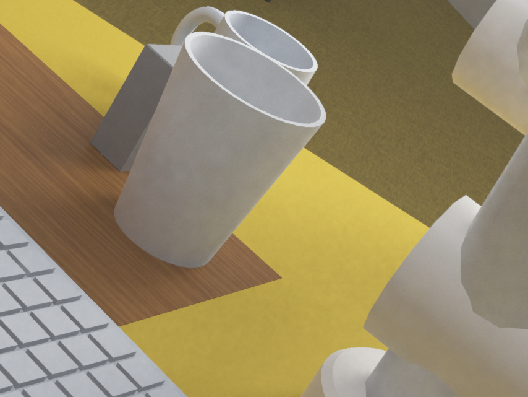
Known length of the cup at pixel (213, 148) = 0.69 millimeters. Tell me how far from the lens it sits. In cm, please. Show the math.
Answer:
0.69 millimeters can't be right, so I'll go by the picture.
Real span ≈ 12.4 cm
Endpoints: (177, 265), (265, 55)
Span in the image = √((265 − 177)² + (265 − 55)²) = 228 px
Focal length ≈ 1360 px
Distance from the camera = focal length × real span ÷ span in the image = 1360 × 12.4 ÷ 228 = 74.0 cm
